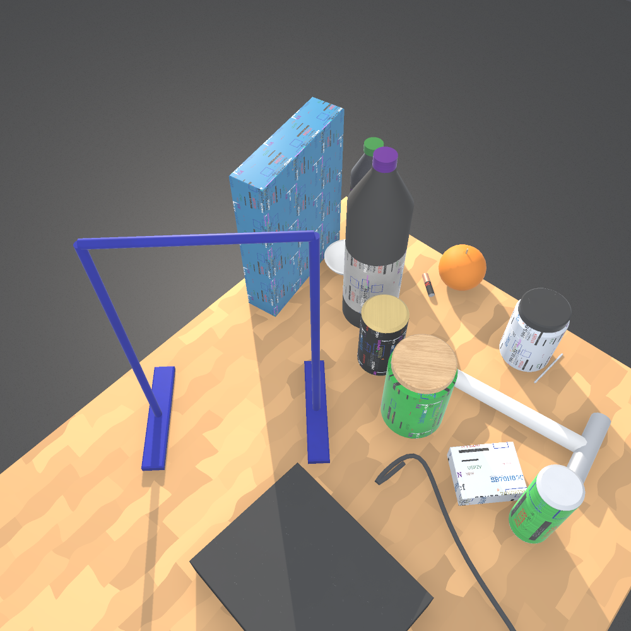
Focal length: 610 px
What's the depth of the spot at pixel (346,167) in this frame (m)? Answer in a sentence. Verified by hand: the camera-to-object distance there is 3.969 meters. Along the camera's viewing axis, the spot at pixel (346,167) is 3.969 meters out.
